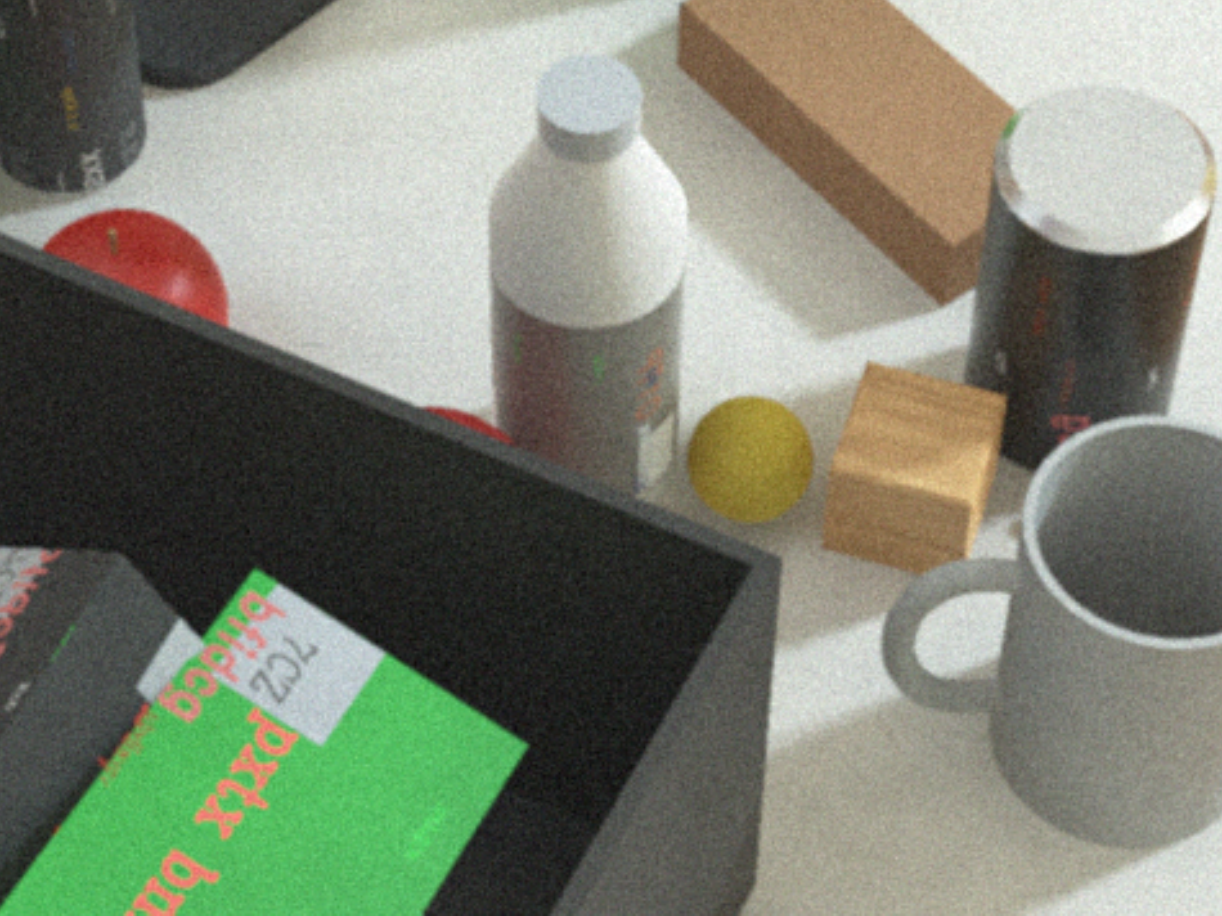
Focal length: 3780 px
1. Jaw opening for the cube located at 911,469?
about 47 mm
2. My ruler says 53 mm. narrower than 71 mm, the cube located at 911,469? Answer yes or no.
yes
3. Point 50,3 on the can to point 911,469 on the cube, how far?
about 347 mm
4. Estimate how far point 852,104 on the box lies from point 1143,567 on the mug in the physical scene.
about 228 mm
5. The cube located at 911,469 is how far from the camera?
about 1289 mm
